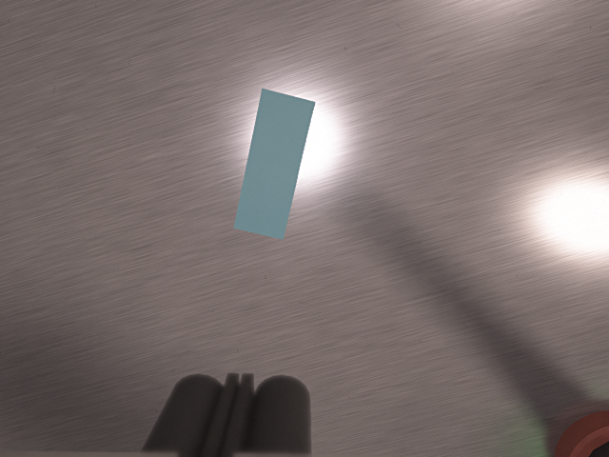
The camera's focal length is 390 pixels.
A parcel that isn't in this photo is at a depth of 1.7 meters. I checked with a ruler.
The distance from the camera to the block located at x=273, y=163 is 0.29 meters.
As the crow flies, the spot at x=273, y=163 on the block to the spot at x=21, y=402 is 0.33 meters.
